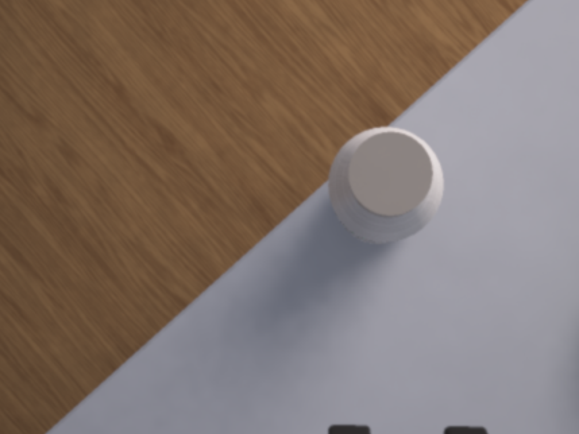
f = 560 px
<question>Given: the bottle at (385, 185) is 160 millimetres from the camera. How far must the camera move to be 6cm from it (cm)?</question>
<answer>10cm</answer>
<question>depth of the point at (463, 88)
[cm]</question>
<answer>24.8cm</answer>
